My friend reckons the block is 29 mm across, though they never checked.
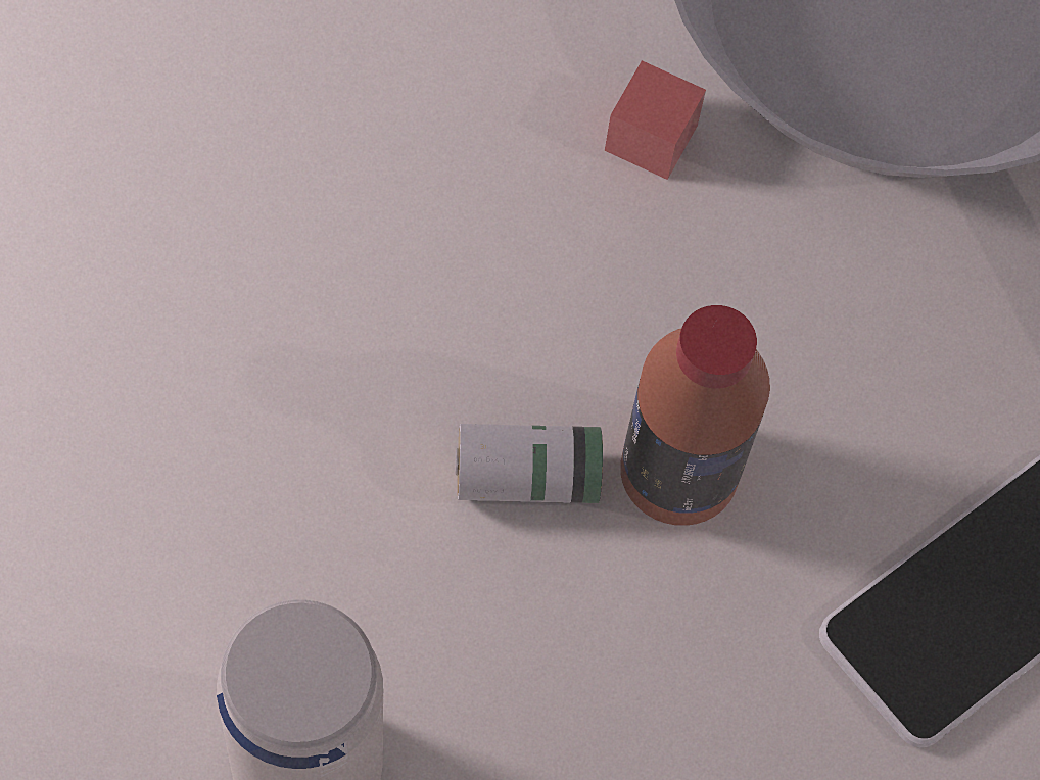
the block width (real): 37 mm
